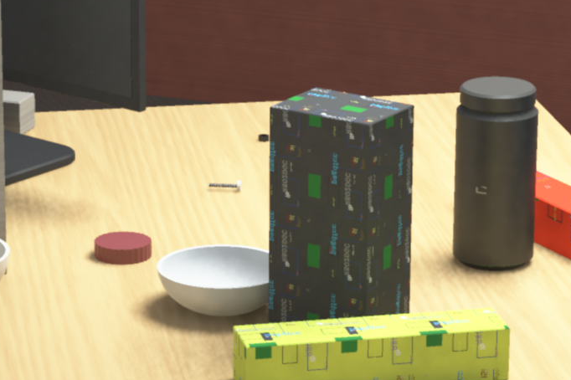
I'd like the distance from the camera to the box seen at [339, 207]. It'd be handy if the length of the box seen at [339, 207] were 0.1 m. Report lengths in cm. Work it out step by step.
Real size ~ 16.9 cm
Edges: (340, 318), (342, 92)
Size in pixels = sqrt((342 - 340)**2 + (318 - 92)**2) = 226 px
Focal length ~ 2830 px
Depth = focal length * real size / size in pixels = 2830 * 16.9 / 226 = 211.6 cm
